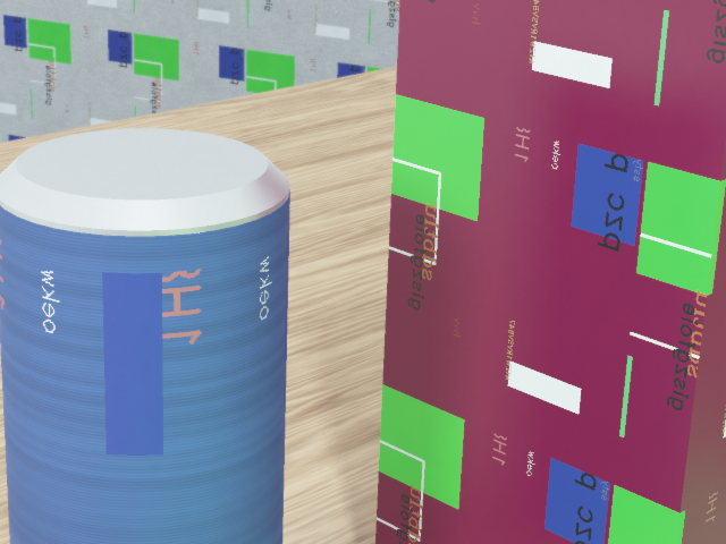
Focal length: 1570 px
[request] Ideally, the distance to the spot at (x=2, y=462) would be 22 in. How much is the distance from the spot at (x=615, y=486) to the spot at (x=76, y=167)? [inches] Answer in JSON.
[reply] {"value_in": 5}
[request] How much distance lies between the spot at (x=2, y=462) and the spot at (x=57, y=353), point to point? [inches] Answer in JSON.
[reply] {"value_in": 8}
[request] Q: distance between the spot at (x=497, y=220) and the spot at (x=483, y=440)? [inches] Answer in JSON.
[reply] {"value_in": 2}
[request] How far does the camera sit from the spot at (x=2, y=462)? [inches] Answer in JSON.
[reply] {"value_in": 18}
